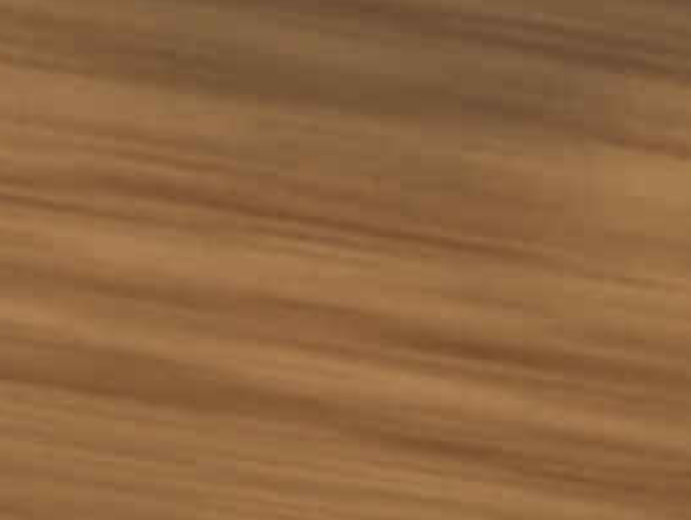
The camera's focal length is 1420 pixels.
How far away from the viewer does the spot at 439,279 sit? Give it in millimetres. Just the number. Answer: 138
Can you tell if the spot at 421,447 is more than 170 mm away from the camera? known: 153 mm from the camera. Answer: Nope
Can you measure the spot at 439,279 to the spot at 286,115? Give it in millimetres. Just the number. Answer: 23
